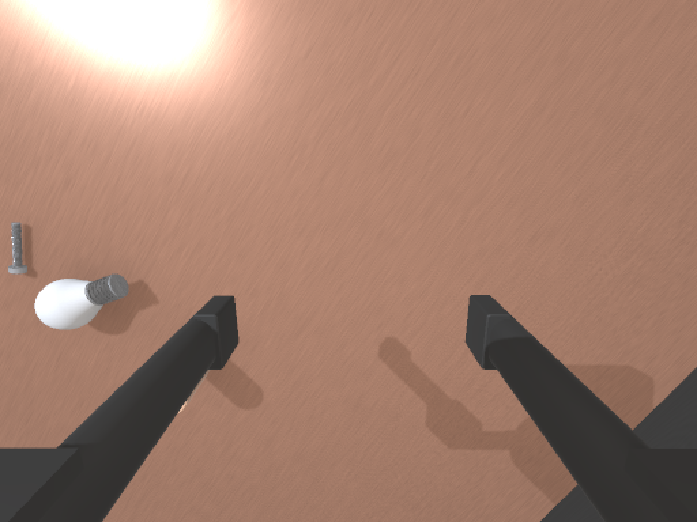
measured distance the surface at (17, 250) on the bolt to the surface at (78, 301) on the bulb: 61 mm
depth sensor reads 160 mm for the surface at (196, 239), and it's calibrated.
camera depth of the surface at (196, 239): 160 mm
